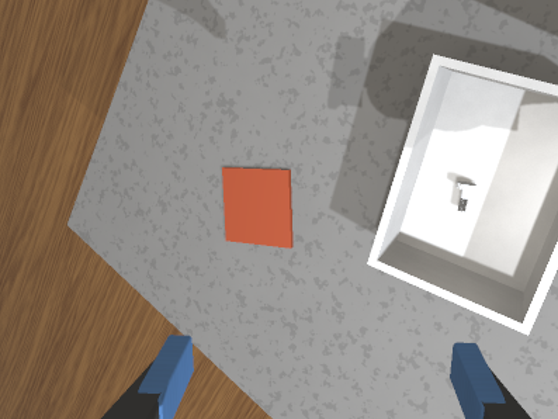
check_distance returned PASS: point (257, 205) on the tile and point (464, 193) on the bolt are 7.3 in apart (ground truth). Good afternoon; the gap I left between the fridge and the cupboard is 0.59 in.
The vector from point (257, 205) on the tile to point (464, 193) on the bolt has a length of 7.3 in.
